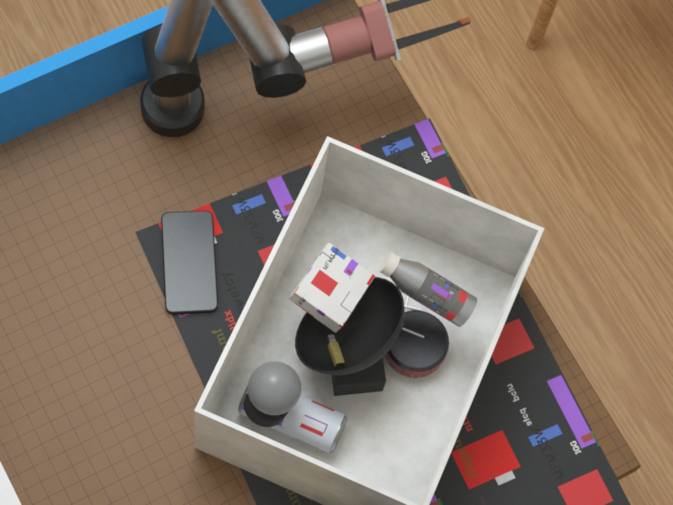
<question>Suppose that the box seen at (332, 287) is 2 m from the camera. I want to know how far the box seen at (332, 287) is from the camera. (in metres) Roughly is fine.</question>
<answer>2 m.</answer>
